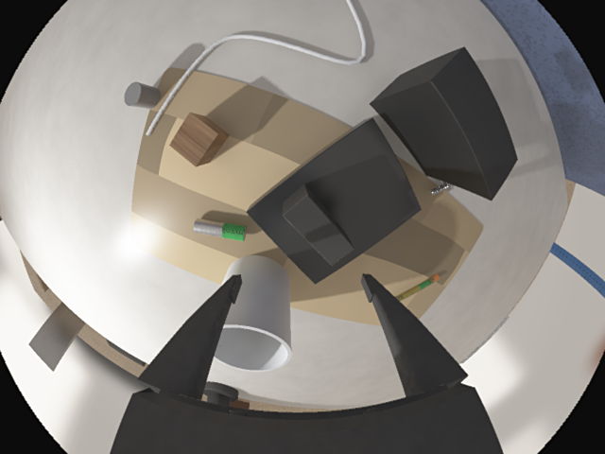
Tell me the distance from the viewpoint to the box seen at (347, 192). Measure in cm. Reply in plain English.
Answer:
Depth: 16 centimetres.
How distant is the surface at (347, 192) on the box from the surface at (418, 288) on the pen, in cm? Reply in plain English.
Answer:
The distance is about 17.4 centimetres.
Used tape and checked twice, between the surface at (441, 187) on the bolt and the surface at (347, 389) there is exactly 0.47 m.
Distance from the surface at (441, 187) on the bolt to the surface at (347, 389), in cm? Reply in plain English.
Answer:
From what you told me, 47 centimetres.
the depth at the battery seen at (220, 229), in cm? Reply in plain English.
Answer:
The camera is 17.2 centimetres from the battery seen at (220, 229).
